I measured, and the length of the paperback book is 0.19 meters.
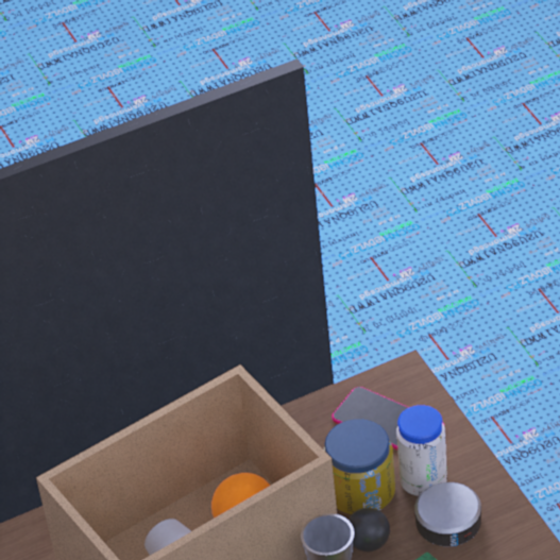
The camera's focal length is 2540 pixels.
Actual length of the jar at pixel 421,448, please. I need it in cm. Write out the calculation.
Depth ≈ 326.9 cm
Edges: (419, 406), (424, 489)
Size in the image = √((424 − 419)² + (489 − 406)²) = 83 px
Actual size = depth × size in the image ÷ focal length = 326.9 × 83 ÷ 2540 = 10.7 cm
